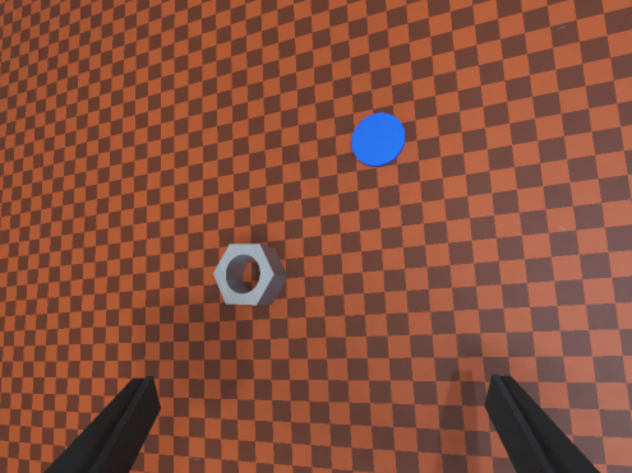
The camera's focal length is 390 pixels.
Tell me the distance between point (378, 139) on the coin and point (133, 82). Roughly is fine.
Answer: ~6 inches
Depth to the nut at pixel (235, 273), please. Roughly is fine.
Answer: ~7 inches
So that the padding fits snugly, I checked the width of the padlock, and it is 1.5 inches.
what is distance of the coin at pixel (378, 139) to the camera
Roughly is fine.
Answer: ~6 inches
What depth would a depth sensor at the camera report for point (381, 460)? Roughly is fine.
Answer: ~6 inches
